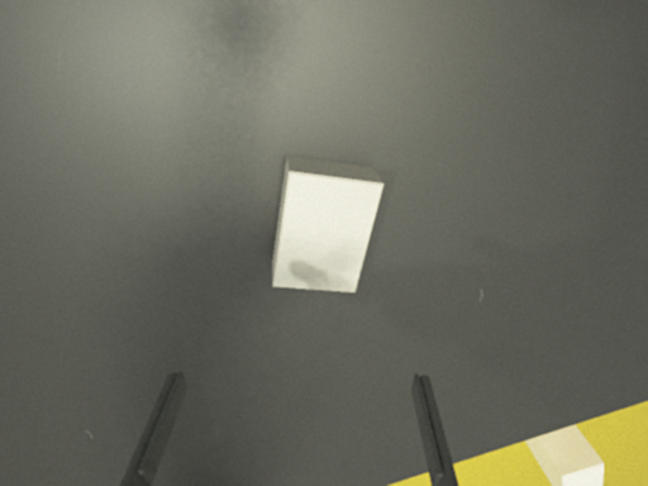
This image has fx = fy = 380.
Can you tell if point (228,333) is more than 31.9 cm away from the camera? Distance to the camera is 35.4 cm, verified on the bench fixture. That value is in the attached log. Yes.
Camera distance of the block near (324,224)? 26.8 cm.
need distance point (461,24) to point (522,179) 13.1 cm.
